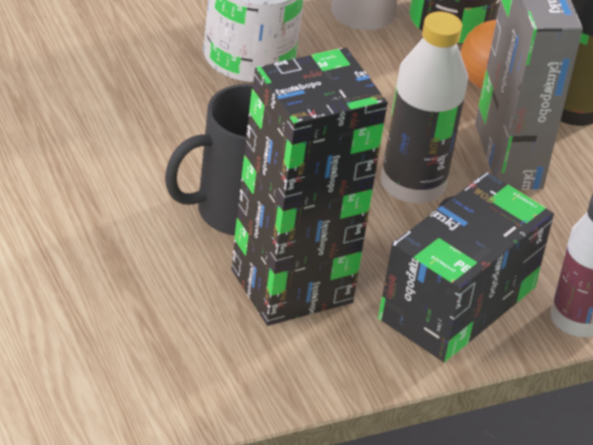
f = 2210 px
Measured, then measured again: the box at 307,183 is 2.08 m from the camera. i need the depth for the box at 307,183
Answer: 2.08 m.
